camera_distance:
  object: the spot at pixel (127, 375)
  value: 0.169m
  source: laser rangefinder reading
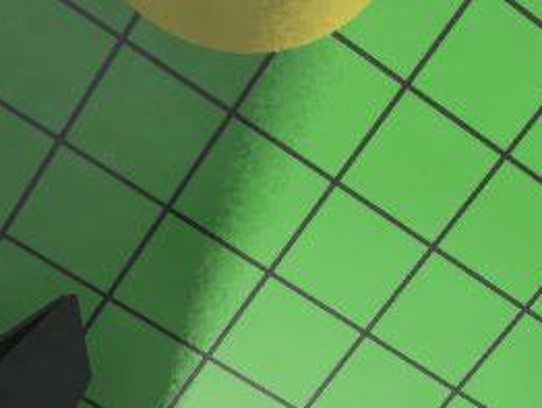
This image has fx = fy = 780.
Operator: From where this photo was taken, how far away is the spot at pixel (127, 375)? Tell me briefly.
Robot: 0.169m.
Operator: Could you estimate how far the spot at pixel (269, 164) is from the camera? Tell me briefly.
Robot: 0.149m from the camera.
